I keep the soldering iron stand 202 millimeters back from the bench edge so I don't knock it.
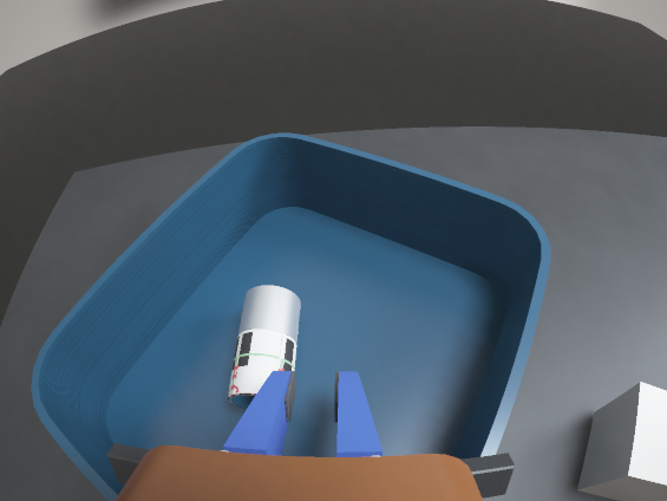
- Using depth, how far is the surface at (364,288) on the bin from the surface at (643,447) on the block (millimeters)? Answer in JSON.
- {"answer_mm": 148}
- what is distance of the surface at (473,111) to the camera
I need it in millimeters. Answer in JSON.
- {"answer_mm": 1603}
